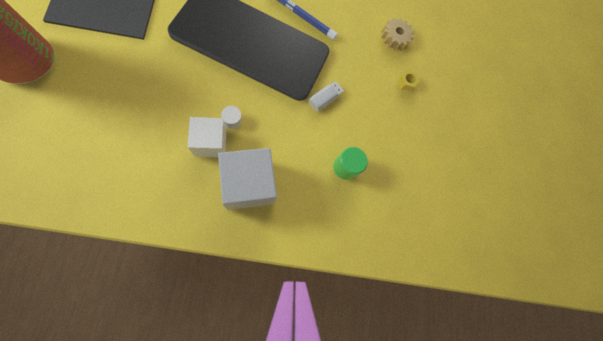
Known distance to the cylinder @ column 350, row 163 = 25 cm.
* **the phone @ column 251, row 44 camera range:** 28 cm.
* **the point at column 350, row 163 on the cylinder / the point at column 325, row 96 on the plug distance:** 8 cm.
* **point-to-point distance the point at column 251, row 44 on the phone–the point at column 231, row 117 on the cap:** 9 cm.
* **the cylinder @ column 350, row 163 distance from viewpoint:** 25 cm.
